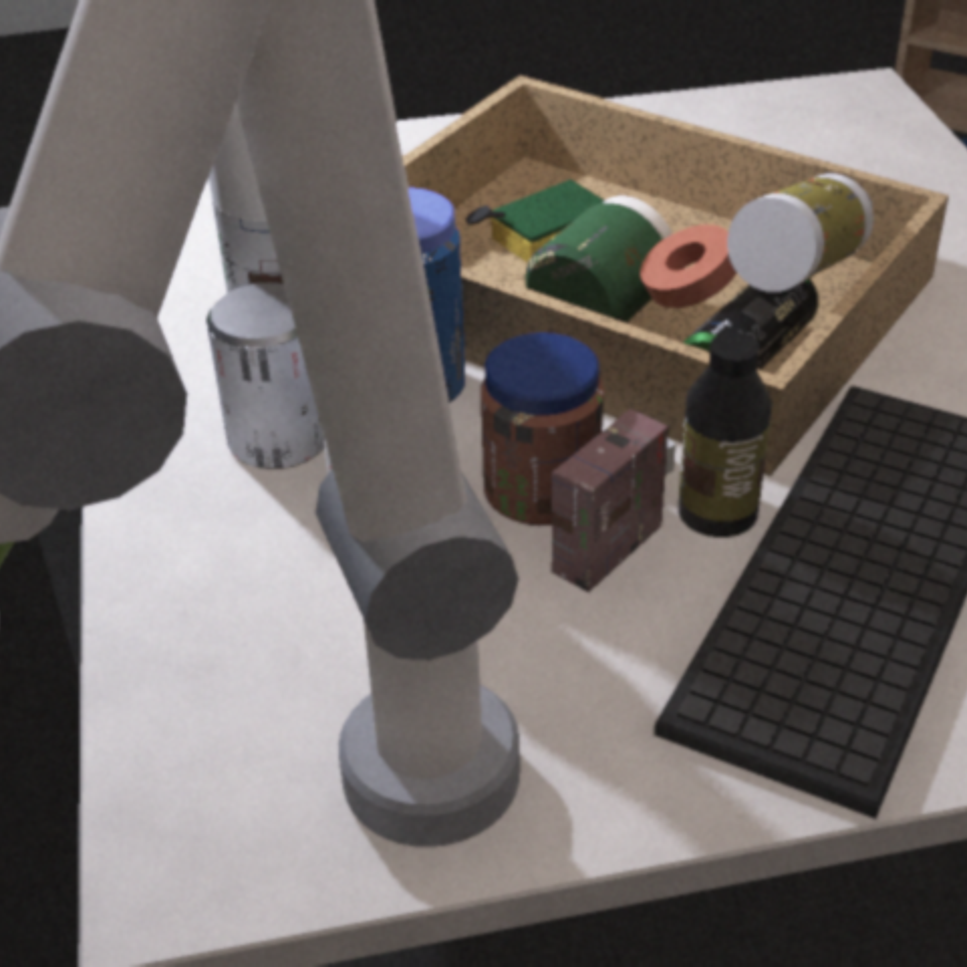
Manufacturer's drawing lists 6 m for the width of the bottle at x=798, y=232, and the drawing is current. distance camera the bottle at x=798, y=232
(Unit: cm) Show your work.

6 m can't be right, so I'll go by the picture.
Real span ≈ 6.3 cm
Edge pixels: (780, 189), (821, 270)
Apparent span = sqrt((821 - 780)^2 + (270 - 189)^2) = 91 px
Focal length ≈ 1500 px
Depth = focal length * real span / apparent span = 1500 * 6.3 / 91 = 103.8 cm
